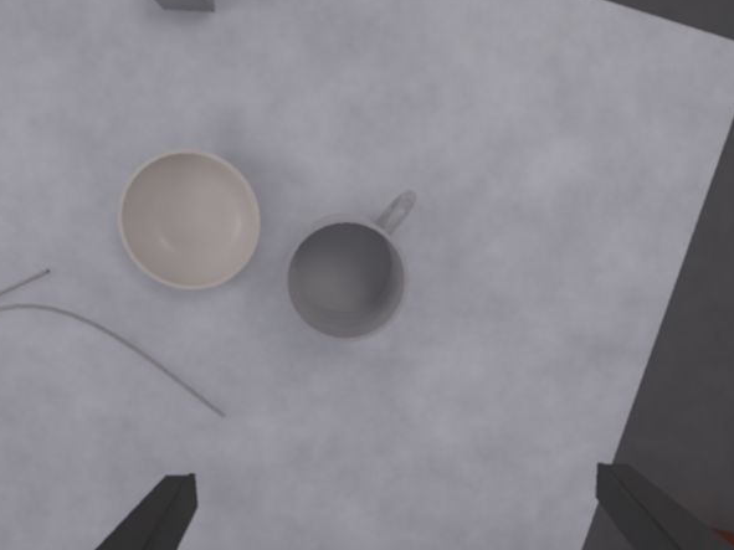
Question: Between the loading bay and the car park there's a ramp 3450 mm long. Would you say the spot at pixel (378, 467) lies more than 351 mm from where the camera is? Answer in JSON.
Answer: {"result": true}

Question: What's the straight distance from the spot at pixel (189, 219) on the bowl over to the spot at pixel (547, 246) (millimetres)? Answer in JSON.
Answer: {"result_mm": 301}

